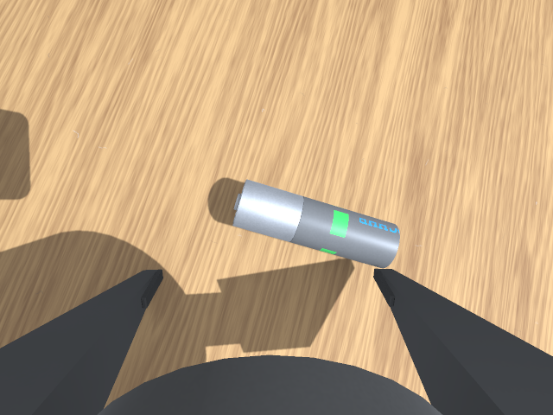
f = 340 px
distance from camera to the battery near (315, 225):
13.8 cm
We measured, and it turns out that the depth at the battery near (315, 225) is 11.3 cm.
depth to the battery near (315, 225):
11.3 cm
